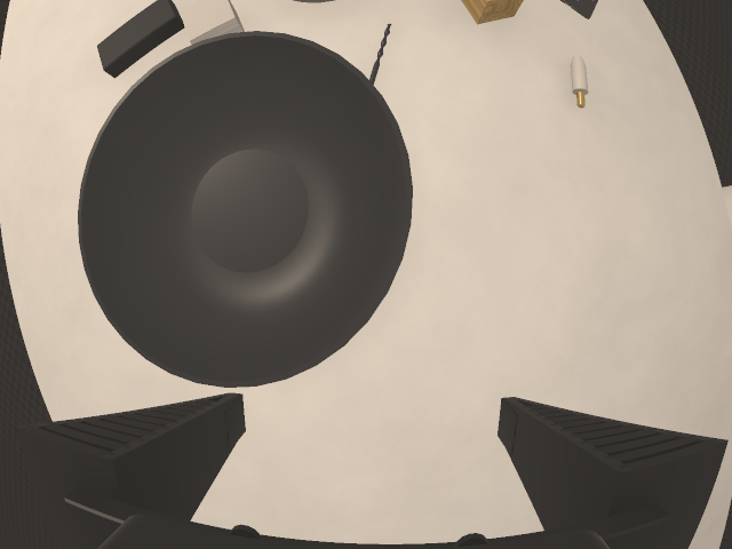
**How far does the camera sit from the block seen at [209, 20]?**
That's 17.6 cm.

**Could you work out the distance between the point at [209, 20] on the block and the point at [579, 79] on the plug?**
The distance is about 23.2 cm.

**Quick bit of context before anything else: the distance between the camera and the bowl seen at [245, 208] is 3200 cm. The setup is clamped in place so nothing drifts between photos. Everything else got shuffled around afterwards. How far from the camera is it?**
I think there's been a mix-up: it looks like 20.7 cm, not 3200 cm.

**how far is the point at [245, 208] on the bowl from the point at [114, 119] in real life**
9.3 cm

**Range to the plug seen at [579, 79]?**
The camera is 19.5 cm from the plug seen at [579, 79].

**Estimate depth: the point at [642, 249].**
Depth: 20.9 cm.

